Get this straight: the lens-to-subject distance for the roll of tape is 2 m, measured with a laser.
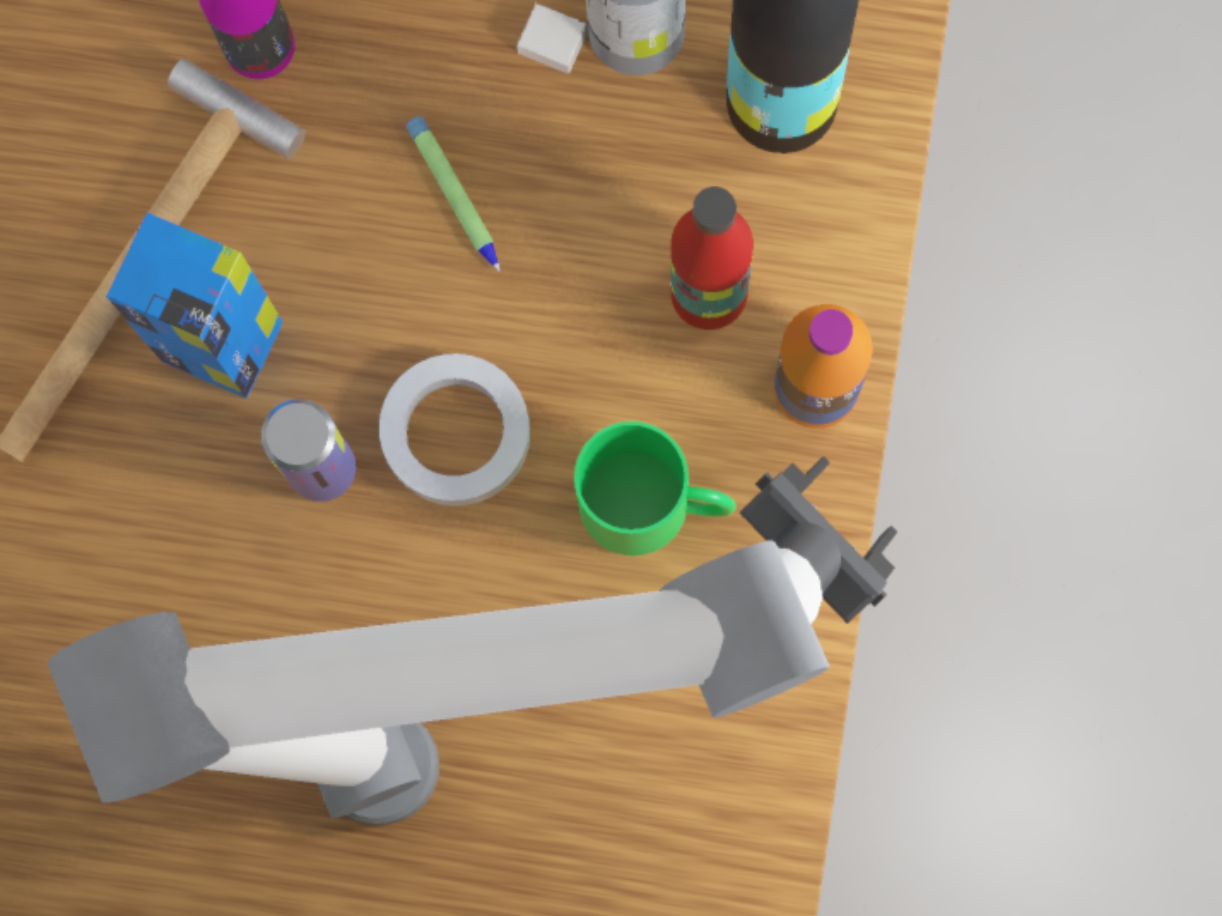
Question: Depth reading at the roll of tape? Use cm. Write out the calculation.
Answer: Distance from the camera ≈ 200.0 cm (as stated)
So the depth is 200.0 cm.
